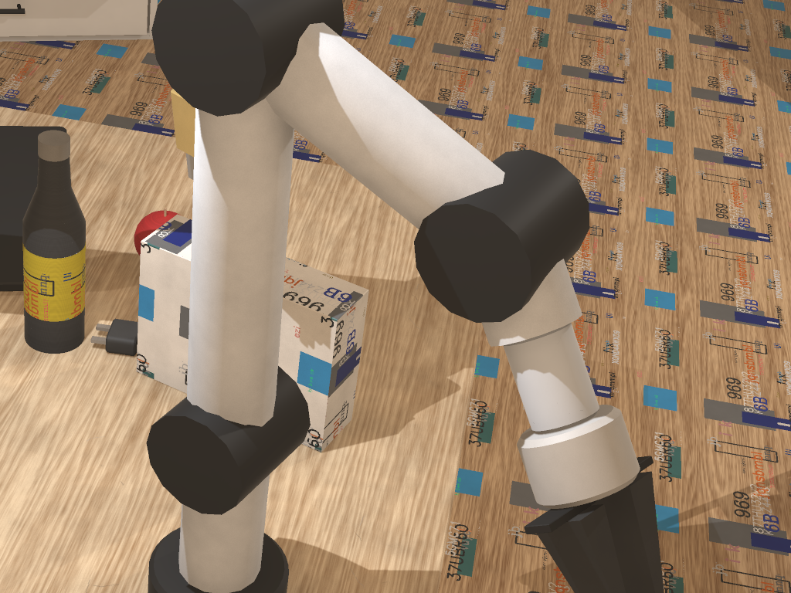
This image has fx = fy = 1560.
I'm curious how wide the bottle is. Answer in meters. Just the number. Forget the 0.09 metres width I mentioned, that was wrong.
0.06
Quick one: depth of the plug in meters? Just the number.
1.57
